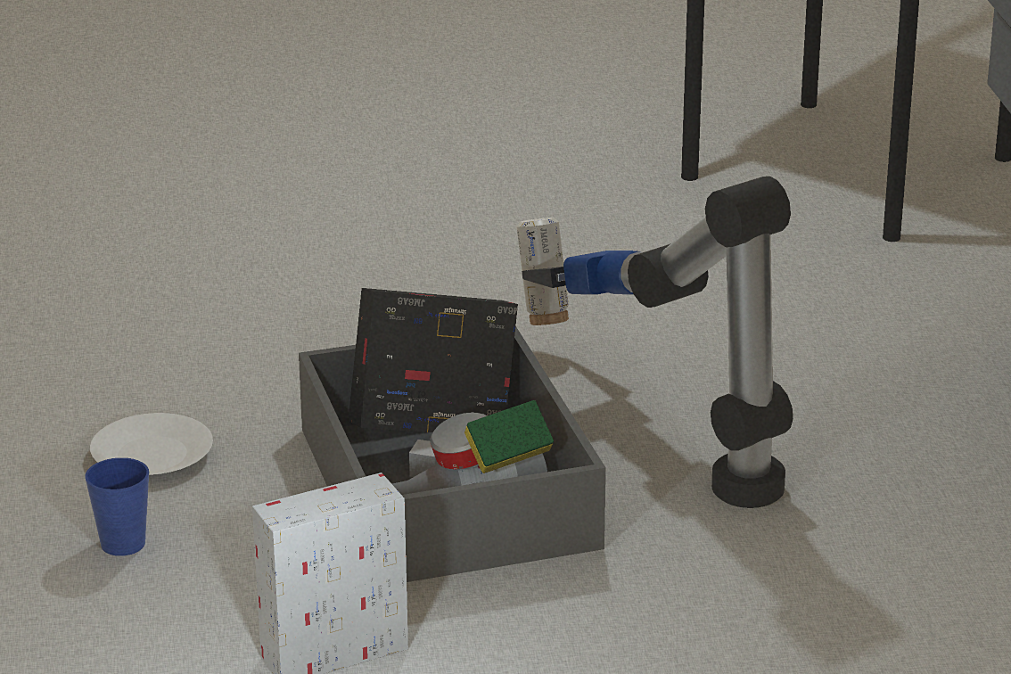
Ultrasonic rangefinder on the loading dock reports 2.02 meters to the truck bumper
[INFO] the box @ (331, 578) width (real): 0.17 meters
